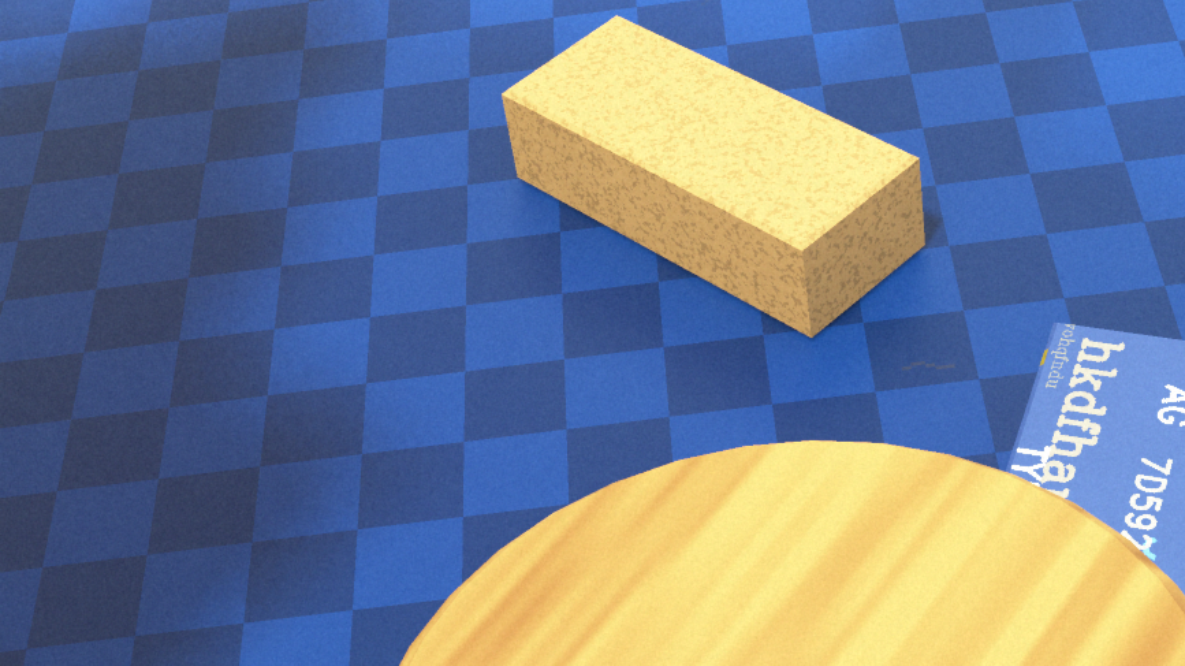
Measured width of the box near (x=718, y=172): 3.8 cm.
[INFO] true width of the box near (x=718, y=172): 3.8 cm
